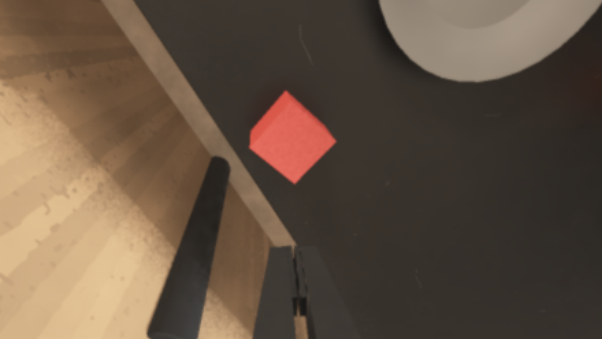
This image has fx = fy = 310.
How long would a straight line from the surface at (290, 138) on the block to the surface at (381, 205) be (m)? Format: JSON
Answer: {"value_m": 0.159}
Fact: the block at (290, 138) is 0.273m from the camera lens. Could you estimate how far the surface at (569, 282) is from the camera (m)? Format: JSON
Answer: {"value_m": 0.462}
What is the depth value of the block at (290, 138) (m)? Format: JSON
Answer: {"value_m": 0.273}
